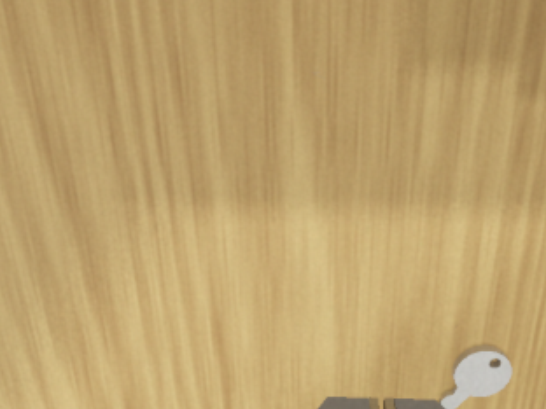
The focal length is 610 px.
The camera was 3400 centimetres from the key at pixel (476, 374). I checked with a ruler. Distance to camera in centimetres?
About 19.1 centimetres, going by the photo. Is 3400 centimetres a typo?
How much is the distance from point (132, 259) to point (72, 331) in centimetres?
3.4 centimetres
